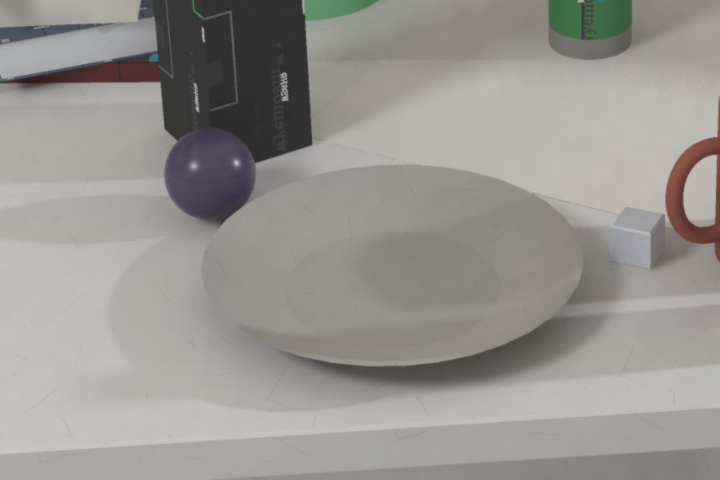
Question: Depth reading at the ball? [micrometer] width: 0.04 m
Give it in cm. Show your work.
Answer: True size = 4.0 cm (as stated)
Edge pixels: (177, 141), (241, 205)
Apparent size = sqrt((241 - 177)^2 + (205 - 141)^2) = 91 px
Focal length: about 2610 px
Distance from the camera = focal length * true size / apparent size = 2610 * 4.0 / 91 = 114.7 cm
